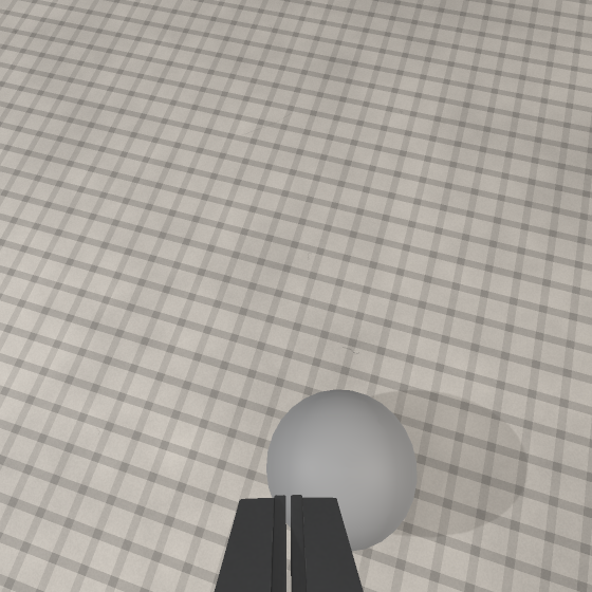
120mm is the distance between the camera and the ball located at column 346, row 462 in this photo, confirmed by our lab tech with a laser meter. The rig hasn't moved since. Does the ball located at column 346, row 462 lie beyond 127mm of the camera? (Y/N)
N.
